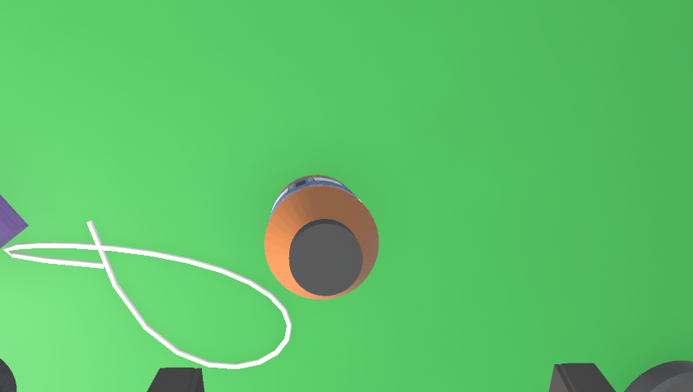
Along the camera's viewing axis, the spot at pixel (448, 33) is 33.9 cm out.
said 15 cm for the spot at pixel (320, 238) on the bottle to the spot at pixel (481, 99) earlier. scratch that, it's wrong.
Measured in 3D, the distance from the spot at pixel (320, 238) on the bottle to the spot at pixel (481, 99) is 16.4 cm.
